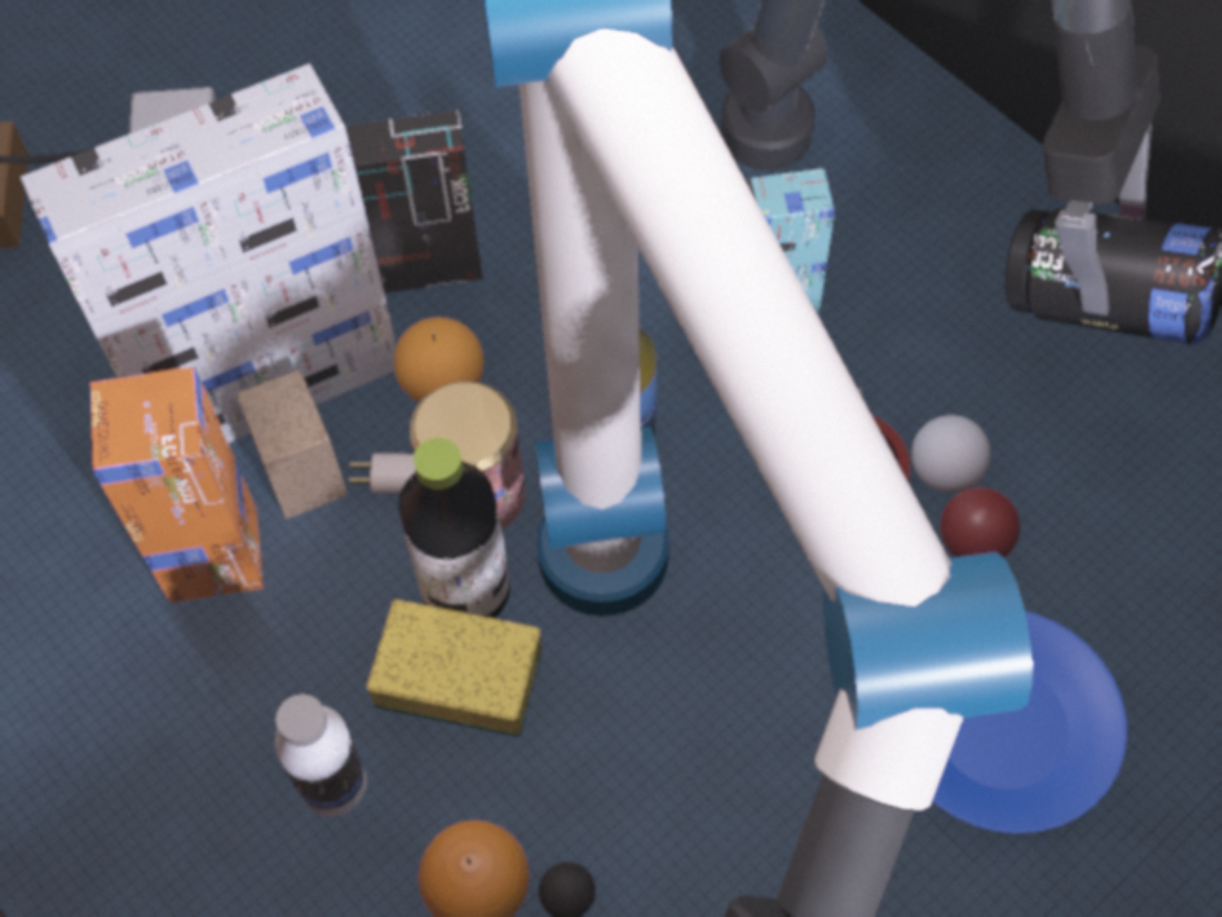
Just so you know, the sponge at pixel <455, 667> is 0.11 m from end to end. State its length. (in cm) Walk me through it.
Physical size = 11.0 cm (as stated)
So the length is 11.0 cm.
